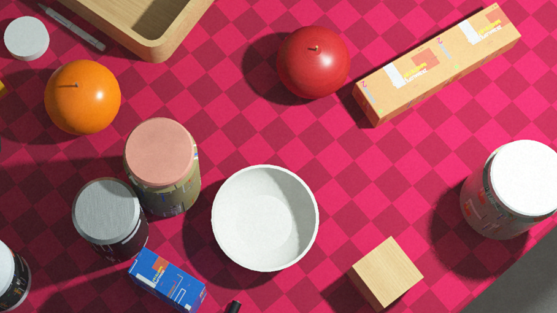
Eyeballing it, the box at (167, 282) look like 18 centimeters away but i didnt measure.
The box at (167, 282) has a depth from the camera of 93 centimeters.
